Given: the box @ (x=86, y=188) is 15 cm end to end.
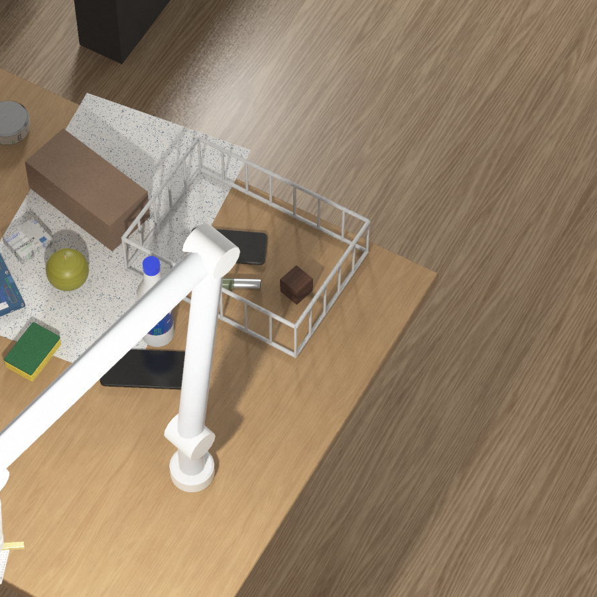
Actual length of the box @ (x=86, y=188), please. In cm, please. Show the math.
Physical span ≈ 15.0 cm (your figure)
No estimate is needed, so the answer is 15.0 cm.
